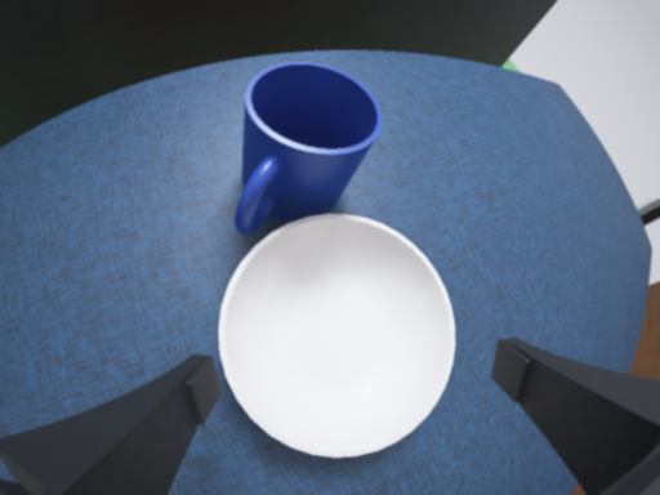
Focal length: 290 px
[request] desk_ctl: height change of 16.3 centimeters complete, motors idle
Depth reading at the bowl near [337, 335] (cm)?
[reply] 18.6
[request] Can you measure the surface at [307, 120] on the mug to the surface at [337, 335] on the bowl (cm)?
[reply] 16.4
